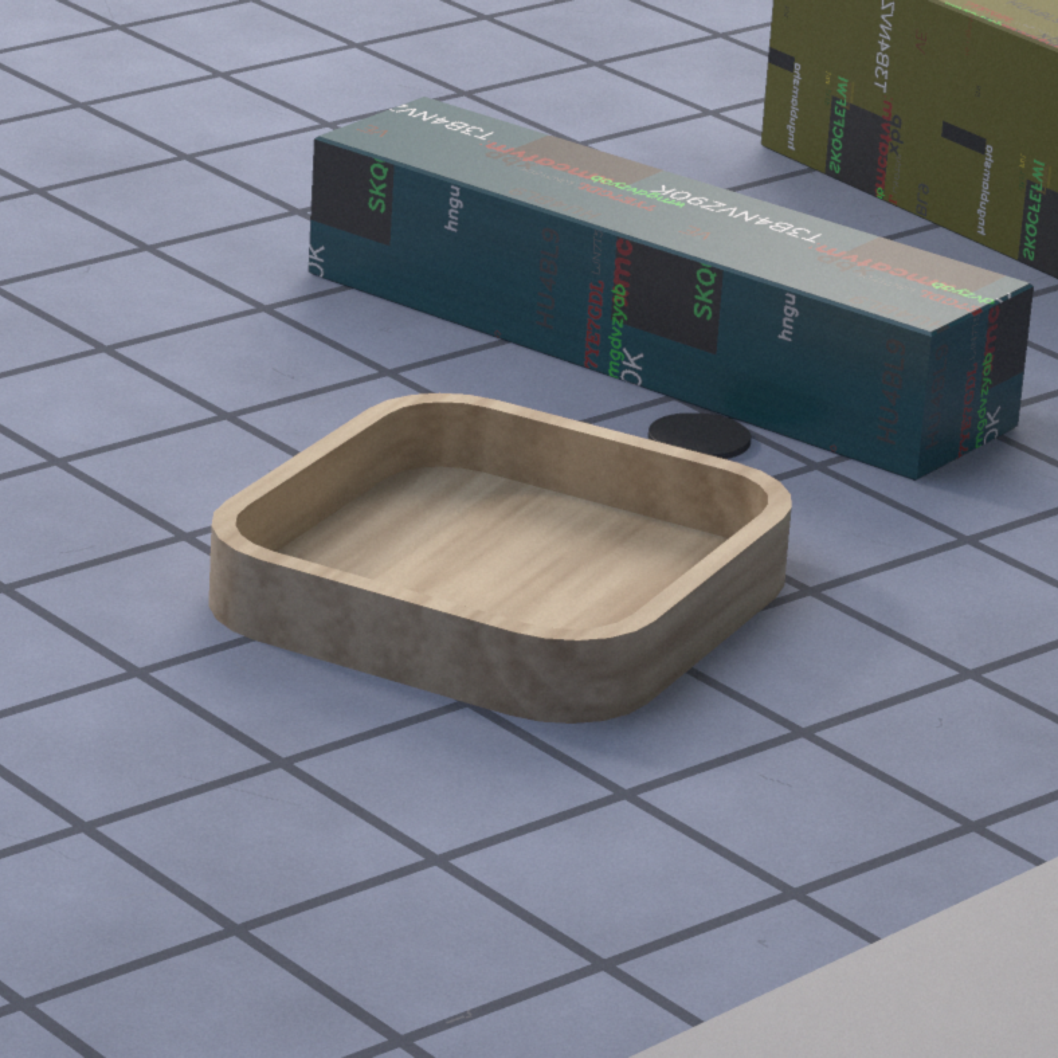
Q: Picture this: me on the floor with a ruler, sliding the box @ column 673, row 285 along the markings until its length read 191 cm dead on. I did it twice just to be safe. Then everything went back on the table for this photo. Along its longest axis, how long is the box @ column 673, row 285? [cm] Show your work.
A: 191 cm can't be right, so I'll go by the picture.
Depth ≈ 115.8 cm
Opposite edges: (313, 178), (1020, 396)
Size in pixels = √((1020 − 313)² + (396 − 178)²) = 740 px
Focal length ≈ 4690 px
True size = depth × size in pixels ÷ focal length = 115.8 × 740 ÷ 4690 = 18.3 cm
